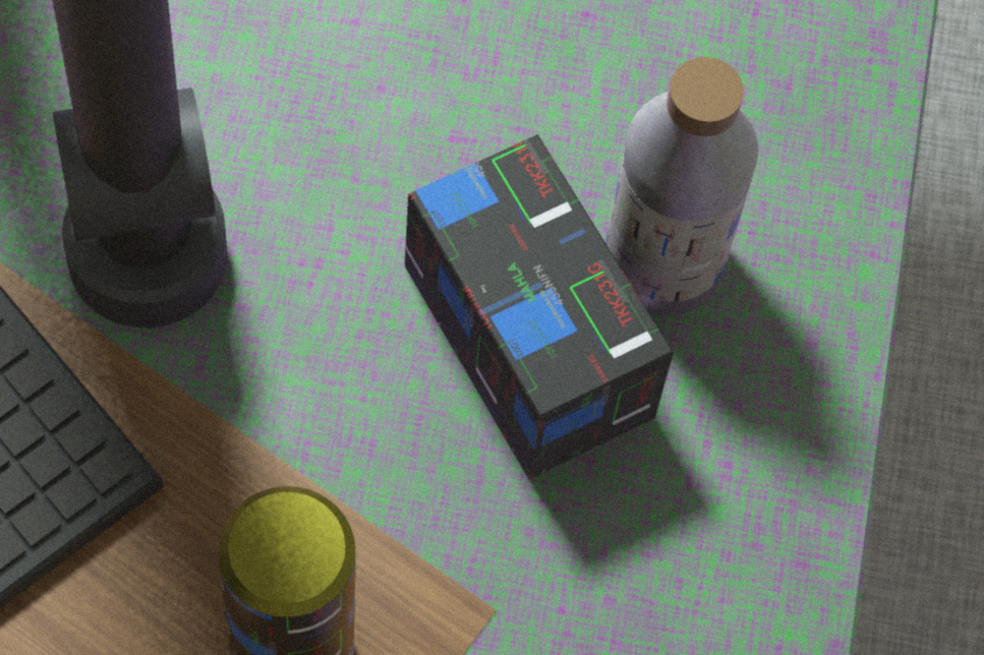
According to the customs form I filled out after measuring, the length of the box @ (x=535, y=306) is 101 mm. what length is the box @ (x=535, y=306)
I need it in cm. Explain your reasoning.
Physical span = 10.1 cm (your figure)
There's nothing to calculate: the length is 10.1 cm.
